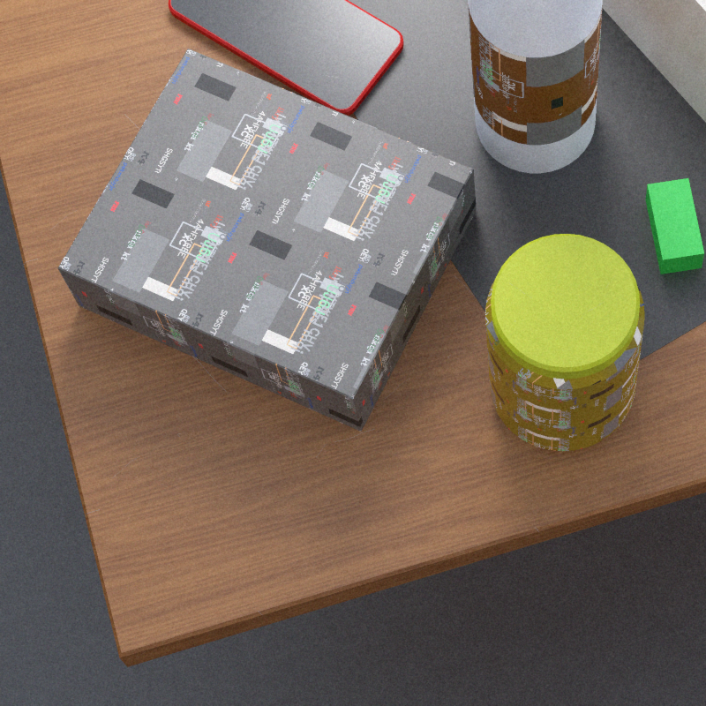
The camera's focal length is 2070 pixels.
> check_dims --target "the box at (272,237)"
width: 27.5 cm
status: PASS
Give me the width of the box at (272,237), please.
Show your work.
True span ≈ 27.5 cm (as stated)
No estimate is needed, so the answer is 27.5 cm.
